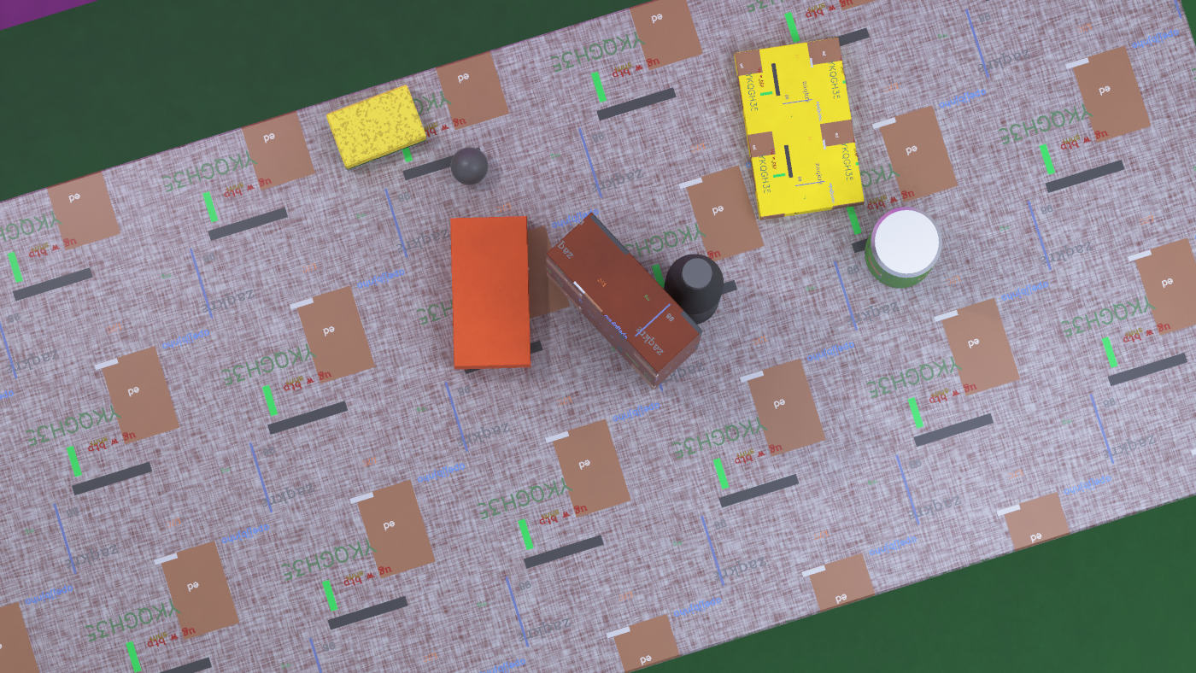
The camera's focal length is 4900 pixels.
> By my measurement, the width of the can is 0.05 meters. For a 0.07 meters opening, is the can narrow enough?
yes
